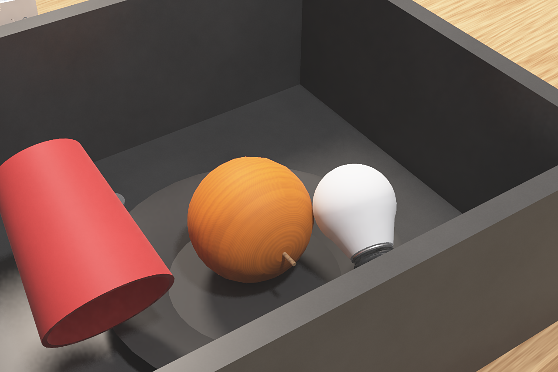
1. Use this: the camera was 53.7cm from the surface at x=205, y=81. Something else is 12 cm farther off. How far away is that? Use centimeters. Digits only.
65.7
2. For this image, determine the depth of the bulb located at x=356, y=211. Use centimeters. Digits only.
40.7
